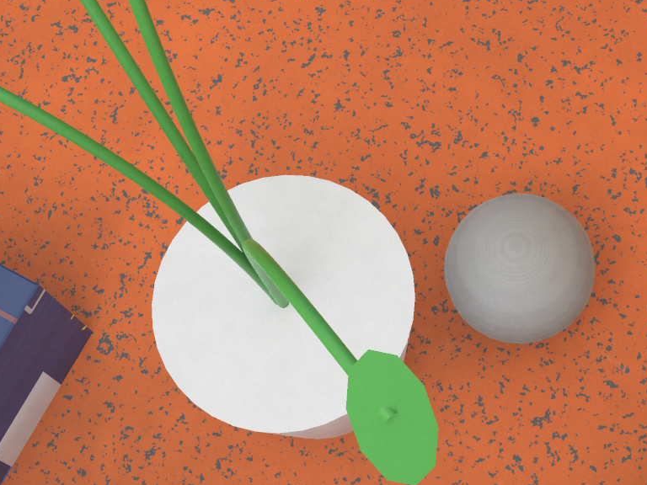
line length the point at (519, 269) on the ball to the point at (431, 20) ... 0.14 meters
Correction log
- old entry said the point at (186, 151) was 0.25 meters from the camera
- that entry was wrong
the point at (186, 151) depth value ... 0.53 meters
